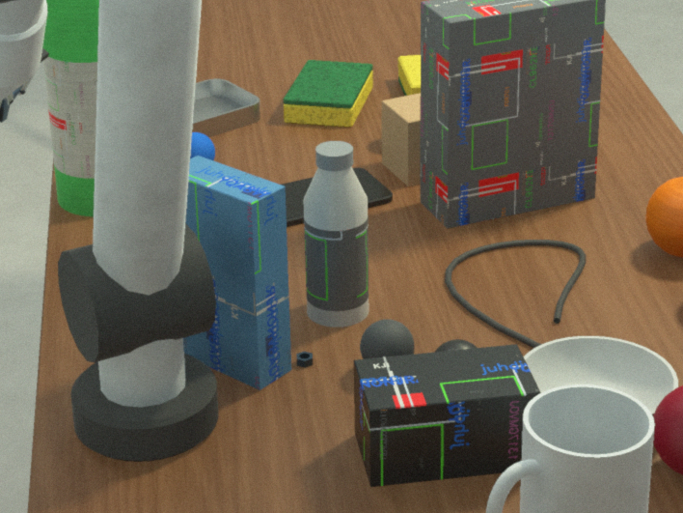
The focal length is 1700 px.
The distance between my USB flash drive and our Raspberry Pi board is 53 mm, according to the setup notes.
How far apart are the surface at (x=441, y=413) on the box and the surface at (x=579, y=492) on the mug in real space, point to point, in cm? 15.1 centimeters
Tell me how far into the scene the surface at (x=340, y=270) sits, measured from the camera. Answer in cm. 138.2 centimeters
